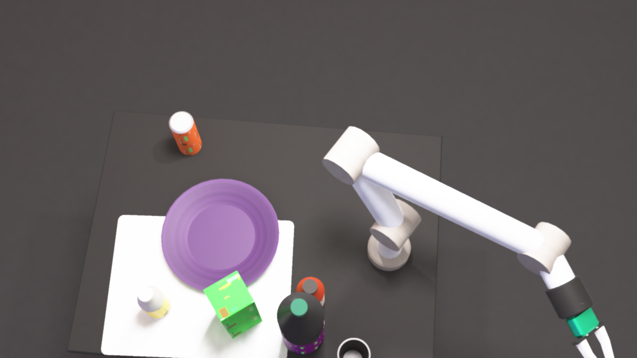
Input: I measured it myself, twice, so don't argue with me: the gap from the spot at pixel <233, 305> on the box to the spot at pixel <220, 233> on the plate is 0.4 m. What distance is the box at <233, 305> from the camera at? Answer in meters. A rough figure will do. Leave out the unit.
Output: 2.1
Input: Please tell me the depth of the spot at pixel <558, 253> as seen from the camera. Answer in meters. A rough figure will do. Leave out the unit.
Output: 2
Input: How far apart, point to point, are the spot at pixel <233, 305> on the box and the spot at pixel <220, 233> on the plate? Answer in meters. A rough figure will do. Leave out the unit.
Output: 0.4
